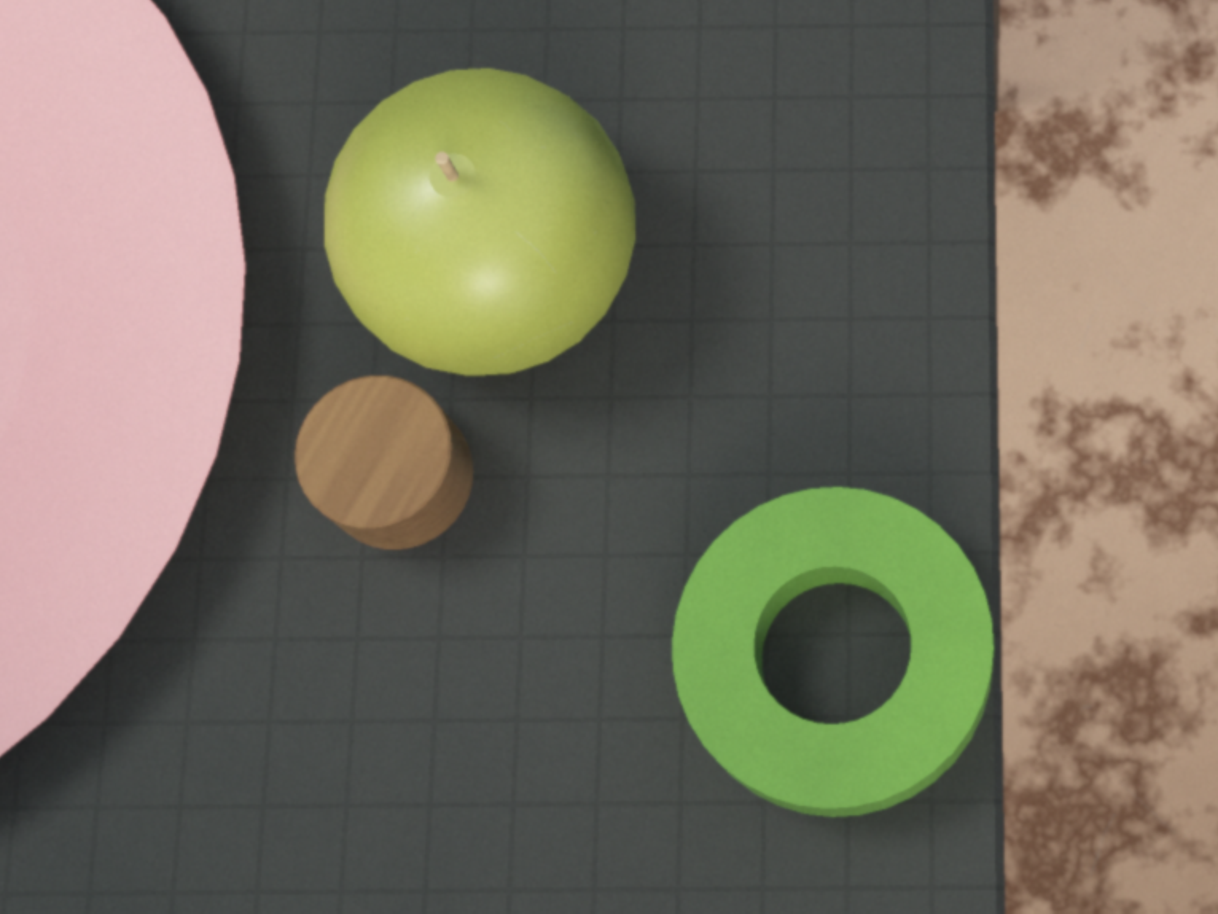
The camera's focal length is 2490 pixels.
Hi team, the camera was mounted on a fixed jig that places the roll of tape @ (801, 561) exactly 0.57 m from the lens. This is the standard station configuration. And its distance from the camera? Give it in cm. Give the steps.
Depth ≈ 57.0 cm (as stated)
Answer: 57.0 cm
